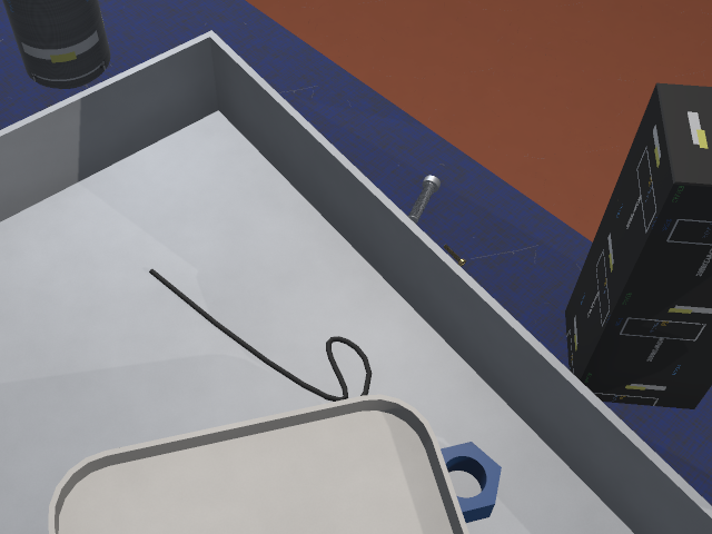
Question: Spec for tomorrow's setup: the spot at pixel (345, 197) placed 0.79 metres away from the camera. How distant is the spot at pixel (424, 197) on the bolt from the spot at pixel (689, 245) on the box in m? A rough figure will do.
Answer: 0.24

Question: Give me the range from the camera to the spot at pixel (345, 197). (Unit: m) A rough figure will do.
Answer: 0.61

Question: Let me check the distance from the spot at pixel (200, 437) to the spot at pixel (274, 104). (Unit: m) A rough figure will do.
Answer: 0.24

